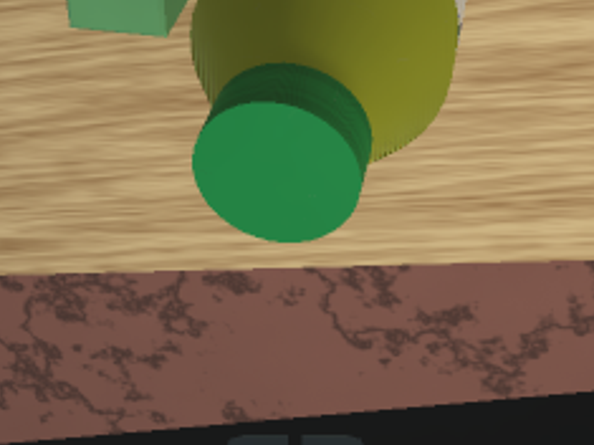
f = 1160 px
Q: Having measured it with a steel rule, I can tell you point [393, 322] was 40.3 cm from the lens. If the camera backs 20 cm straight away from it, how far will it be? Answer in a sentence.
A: That would be 60.3 cm.
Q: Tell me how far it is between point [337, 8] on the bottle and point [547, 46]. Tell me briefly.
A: 13.2 cm
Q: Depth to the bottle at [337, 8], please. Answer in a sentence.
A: That's 21 cm.
